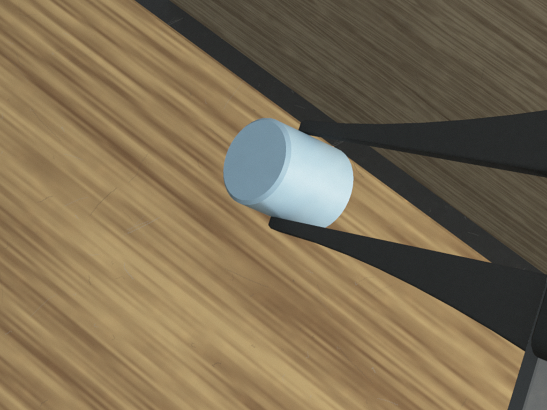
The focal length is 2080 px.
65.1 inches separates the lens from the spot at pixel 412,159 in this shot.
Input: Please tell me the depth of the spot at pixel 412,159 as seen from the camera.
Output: 65.1 inches
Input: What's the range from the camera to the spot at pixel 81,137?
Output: about 37.1 inches
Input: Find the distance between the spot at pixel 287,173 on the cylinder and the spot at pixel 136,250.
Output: about 9.9 inches
